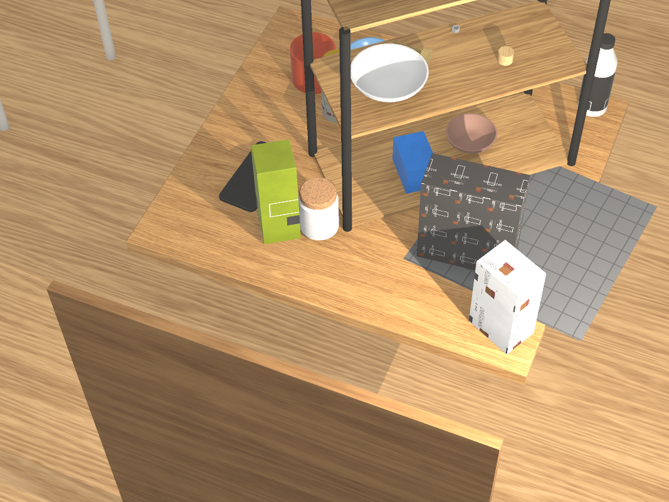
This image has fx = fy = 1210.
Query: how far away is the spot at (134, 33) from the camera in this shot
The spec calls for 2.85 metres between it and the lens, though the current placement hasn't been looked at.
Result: Approximately 3.55 metres
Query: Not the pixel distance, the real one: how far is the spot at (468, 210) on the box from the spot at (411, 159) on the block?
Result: Approximately 0.23 metres
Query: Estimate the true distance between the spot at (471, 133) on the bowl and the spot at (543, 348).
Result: Approximately 0.78 metres
